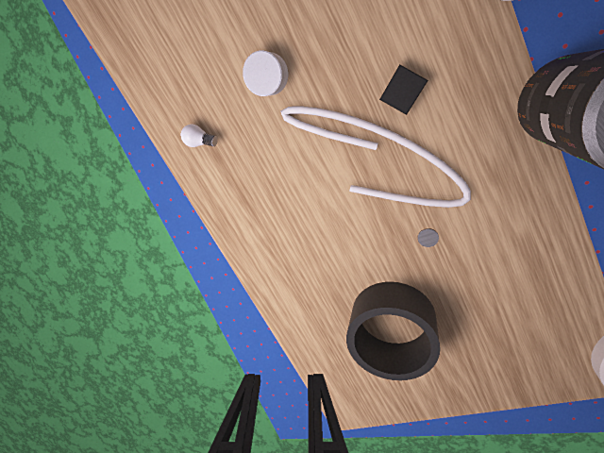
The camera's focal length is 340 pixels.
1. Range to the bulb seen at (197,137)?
Approx. 34.6cm.
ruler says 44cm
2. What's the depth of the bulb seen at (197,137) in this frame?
44cm.
